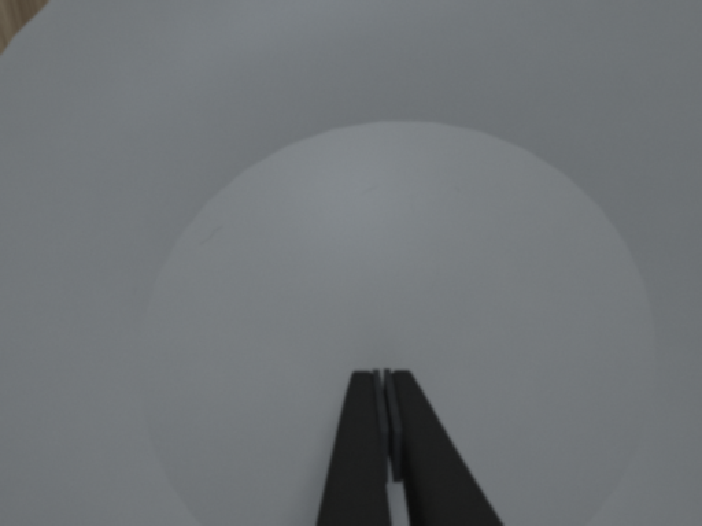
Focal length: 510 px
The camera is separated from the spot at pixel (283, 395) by 15.4 cm.
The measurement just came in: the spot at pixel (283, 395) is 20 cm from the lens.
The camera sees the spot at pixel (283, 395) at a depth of 20 cm.
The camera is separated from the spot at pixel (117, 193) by 17.7 cm.
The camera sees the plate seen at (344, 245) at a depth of 18.9 cm.
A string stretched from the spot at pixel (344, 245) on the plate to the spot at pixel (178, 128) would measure 7 cm.
